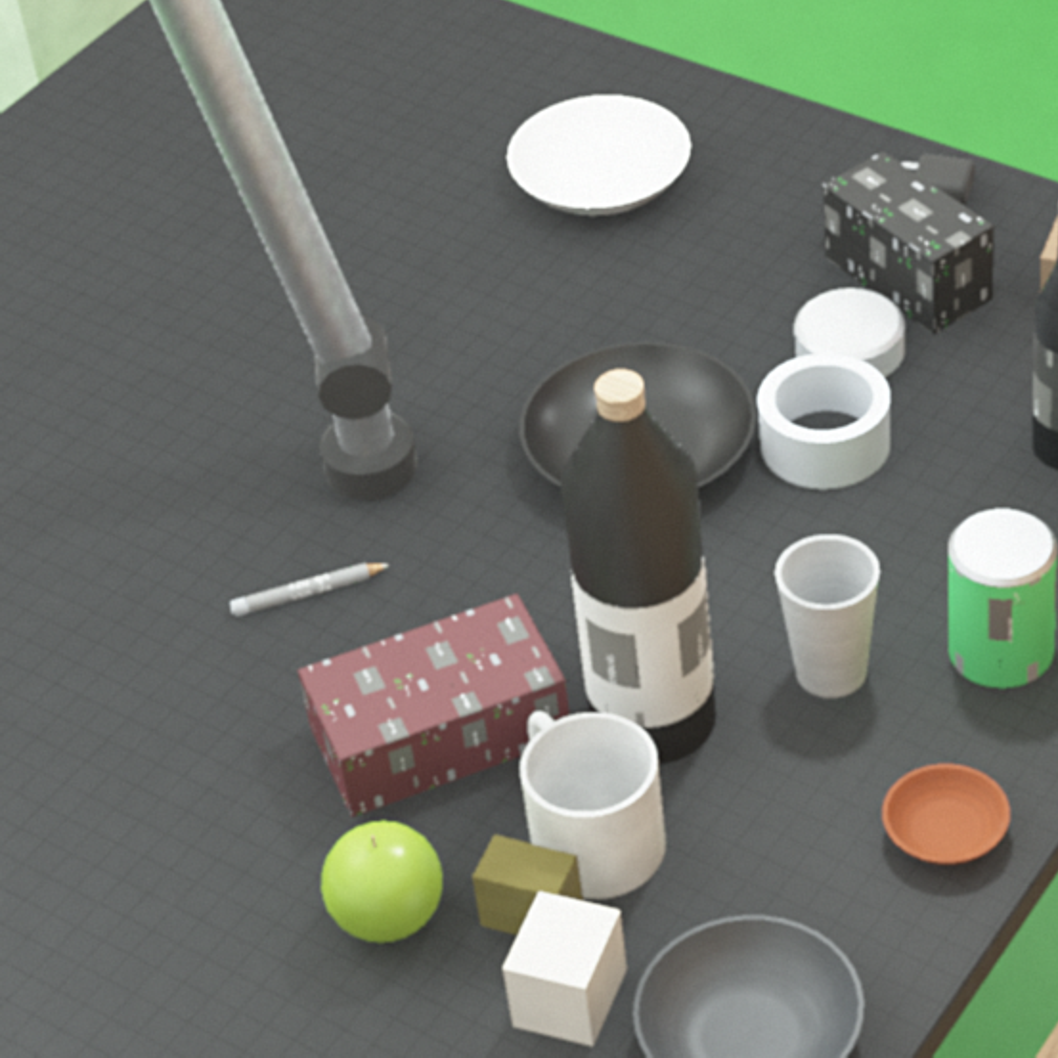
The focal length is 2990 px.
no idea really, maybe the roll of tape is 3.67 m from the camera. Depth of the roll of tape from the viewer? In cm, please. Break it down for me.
Physical size: about 9.6 cm
Opposite edges: (760, 420), (888, 420)
Apparent size = 888 - 760 = 128 px
Depth = focal length * physical size / apparent size = 2990 * 9.6 / 128 = 224.2 cm
